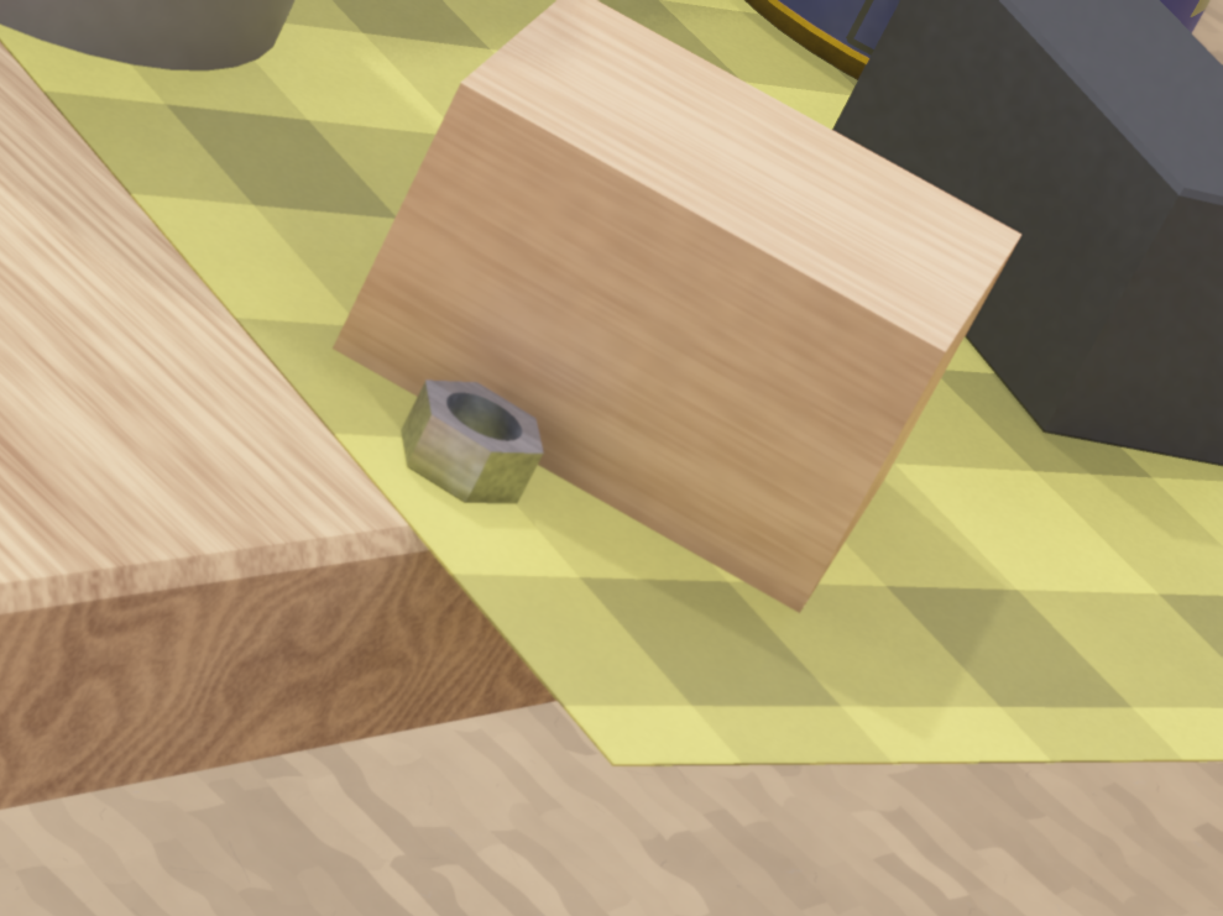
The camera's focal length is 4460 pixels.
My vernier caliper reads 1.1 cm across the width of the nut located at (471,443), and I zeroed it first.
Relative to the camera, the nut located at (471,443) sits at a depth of 35.8 cm.
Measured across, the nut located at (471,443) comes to 1.1 cm.
